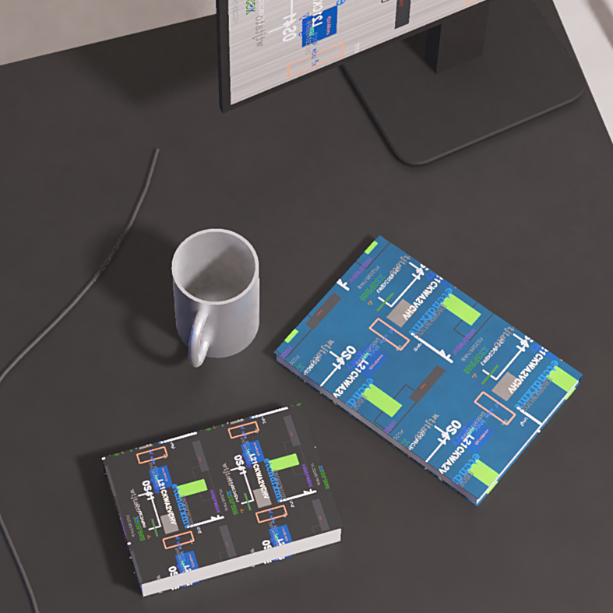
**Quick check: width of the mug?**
~0.3 ft

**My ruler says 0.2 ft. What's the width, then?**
0.2 ft

